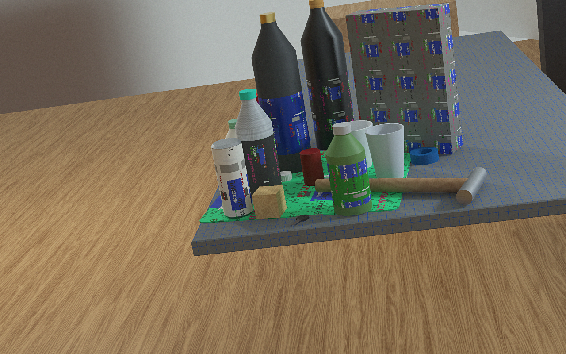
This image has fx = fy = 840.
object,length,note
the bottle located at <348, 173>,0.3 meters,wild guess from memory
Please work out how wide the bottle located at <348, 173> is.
0.06 meters
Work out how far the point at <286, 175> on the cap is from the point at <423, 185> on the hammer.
0.3 meters
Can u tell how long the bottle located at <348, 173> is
0.15 meters
